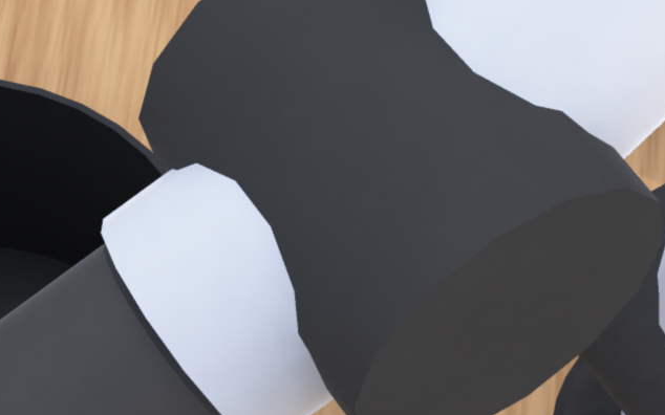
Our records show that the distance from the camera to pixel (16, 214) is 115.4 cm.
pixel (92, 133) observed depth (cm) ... 108.7
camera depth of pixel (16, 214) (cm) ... 115.4
